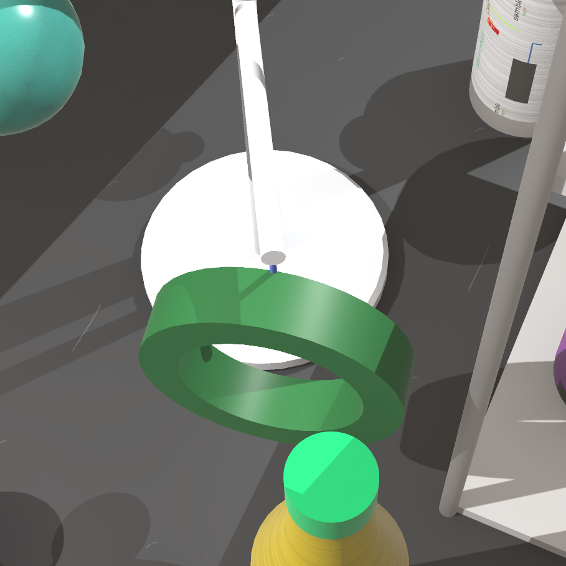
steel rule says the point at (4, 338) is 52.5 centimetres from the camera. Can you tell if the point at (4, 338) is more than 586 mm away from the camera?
no
